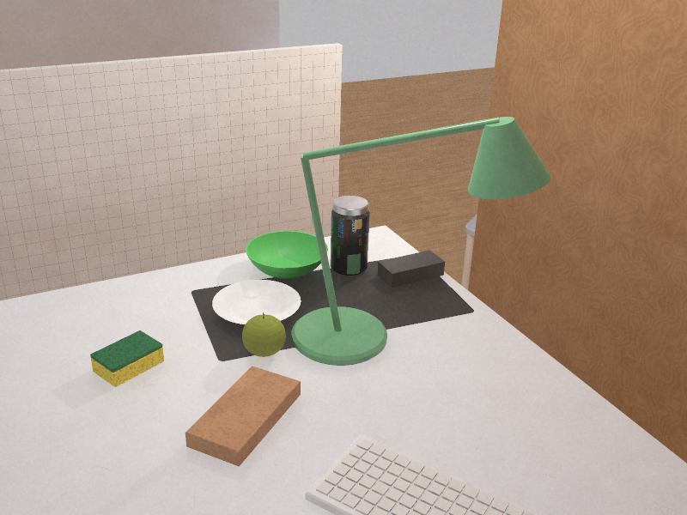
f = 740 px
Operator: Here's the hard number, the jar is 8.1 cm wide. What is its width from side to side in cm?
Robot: 8.1 cm.
